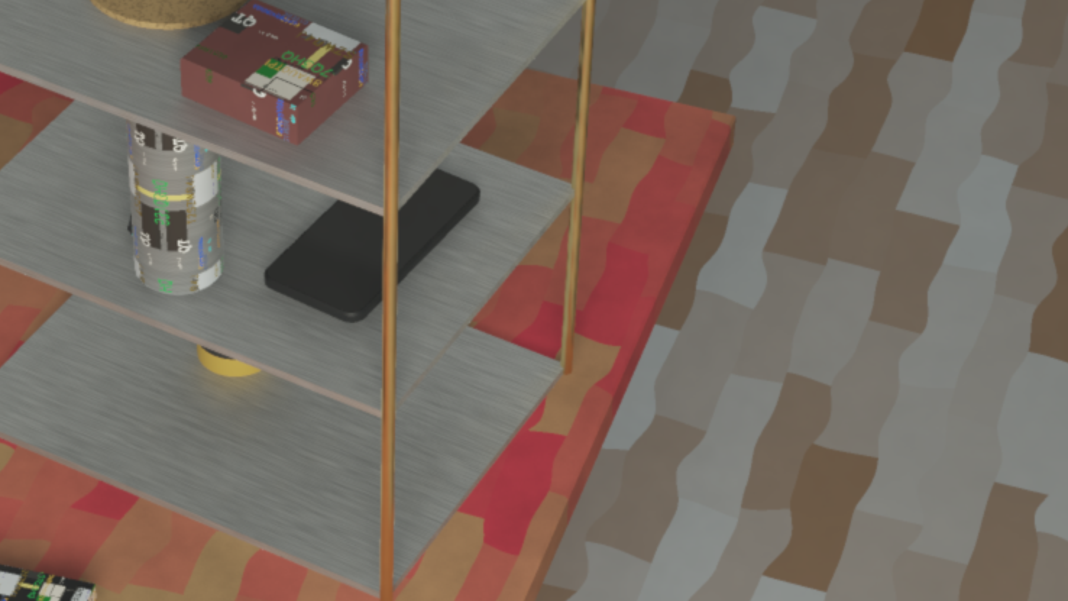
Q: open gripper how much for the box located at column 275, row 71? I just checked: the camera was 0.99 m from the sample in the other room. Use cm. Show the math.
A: Depth ≈ 173.2 cm
Endpoints: (204, 40), (345, 101)
Size in pixels = sqrt((345 - 204)^2 + (101 - 40)^2) = 154 px
Focal length ≈ 3110 px
Real size = depth * size in pixels / focal length = 173.2 * 154 / 3110 = 8.6 cm
